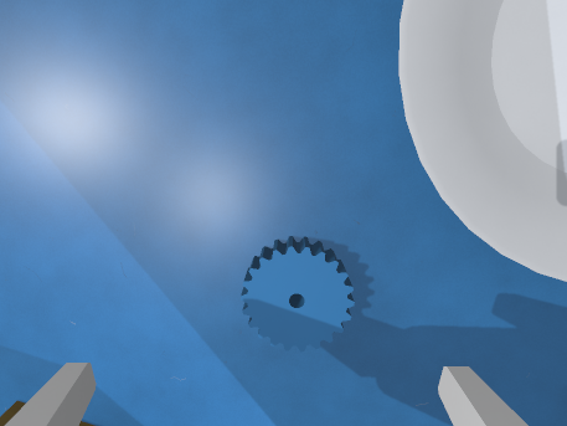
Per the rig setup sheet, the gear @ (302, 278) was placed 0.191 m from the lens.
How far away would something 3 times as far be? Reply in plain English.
Going by the figure you gave, it's 0.573 m.

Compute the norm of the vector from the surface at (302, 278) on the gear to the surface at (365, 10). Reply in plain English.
0.135 m

